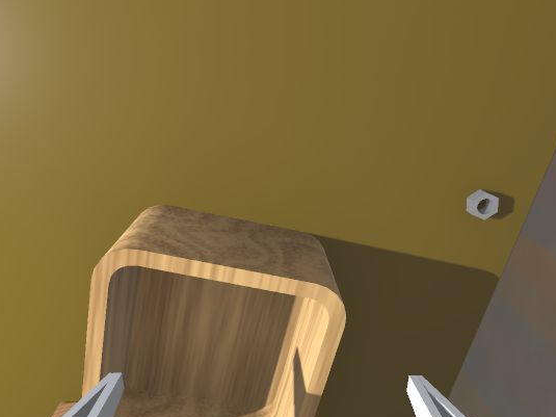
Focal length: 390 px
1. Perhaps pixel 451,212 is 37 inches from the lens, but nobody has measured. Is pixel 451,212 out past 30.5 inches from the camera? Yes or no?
No
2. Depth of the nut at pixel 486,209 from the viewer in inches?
I'd say 6.2 inches.
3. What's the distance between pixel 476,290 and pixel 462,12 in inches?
It's about 4.3 inches.
